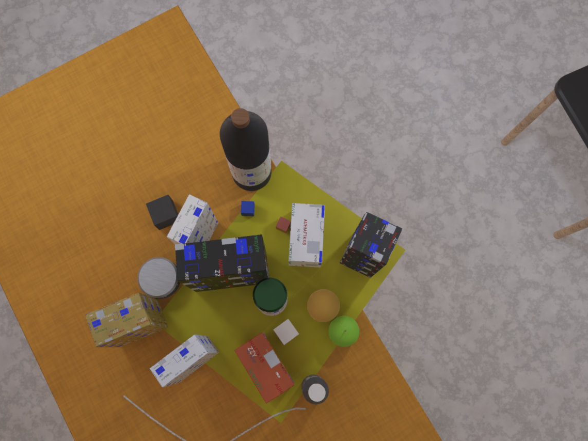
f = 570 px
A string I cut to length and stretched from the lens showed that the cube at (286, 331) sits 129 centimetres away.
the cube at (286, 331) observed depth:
129 centimetres
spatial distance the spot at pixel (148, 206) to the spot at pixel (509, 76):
175 centimetres
